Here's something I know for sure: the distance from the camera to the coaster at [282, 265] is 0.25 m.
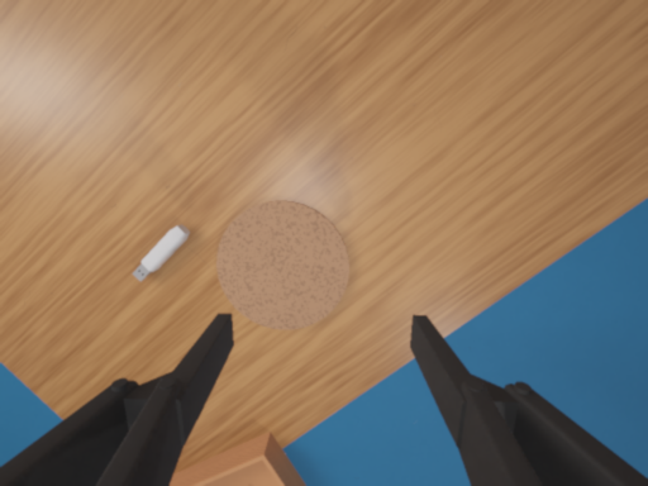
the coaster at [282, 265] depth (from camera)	0.25 m
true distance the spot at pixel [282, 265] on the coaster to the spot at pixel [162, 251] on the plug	0.091 m
